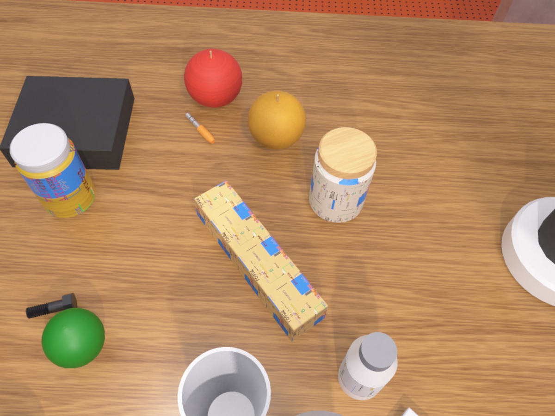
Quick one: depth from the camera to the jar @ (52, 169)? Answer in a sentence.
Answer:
It's about 516 mm away.
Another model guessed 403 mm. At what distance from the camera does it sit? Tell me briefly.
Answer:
Looks like 516 mm.
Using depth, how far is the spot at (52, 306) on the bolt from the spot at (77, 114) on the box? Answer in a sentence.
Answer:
I'd say 241 mm.
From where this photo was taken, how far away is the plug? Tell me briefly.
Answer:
Depth: 651 mm.
